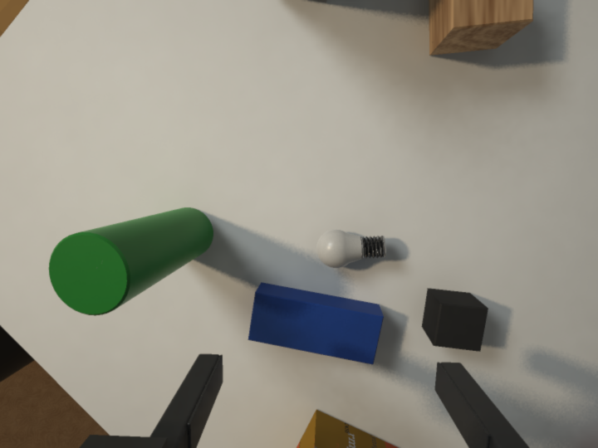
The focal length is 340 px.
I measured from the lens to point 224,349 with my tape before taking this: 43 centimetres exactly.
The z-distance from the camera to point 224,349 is 43 centimetres.
